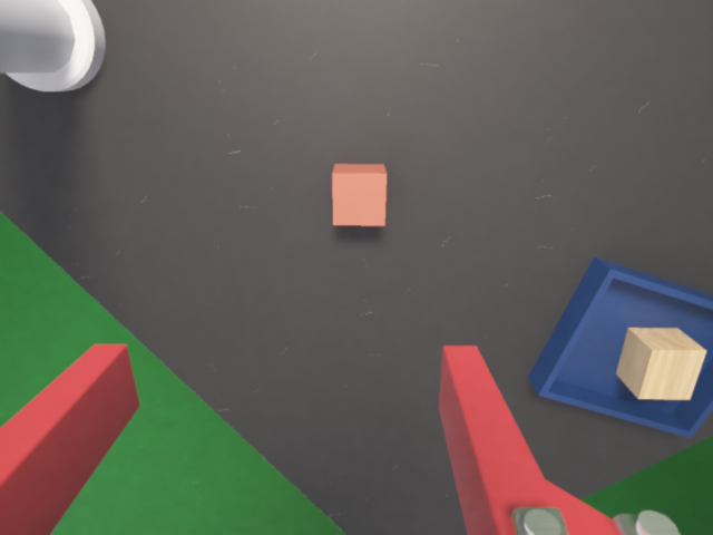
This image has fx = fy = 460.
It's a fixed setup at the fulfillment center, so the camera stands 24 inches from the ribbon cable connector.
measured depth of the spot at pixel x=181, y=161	16.4 inches.
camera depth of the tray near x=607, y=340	18.9 inches.
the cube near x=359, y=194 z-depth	15 inches.
